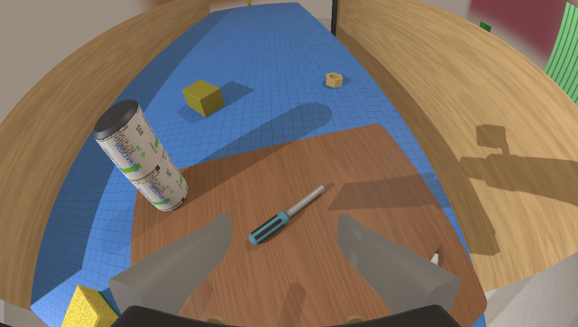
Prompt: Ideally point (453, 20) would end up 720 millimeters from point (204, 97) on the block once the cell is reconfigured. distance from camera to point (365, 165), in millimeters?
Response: 258

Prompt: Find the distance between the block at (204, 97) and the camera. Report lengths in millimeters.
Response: 310

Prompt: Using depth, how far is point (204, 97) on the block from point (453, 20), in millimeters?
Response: 680

